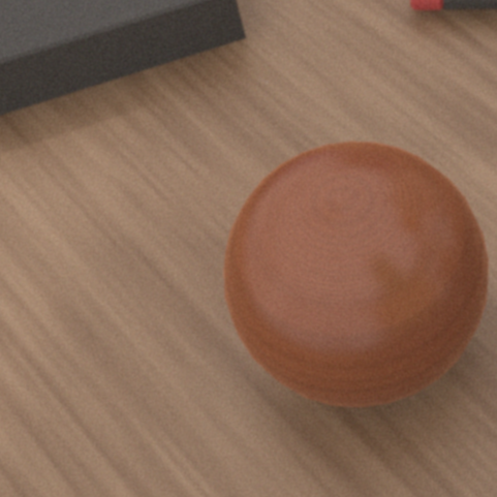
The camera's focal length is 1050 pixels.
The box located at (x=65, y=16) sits 11 inches from the camera.
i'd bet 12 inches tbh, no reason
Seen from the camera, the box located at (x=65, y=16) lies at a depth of 11 inches.
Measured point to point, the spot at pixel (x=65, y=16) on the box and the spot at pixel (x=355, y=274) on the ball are 5 inches apart.
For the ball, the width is 2 inches.
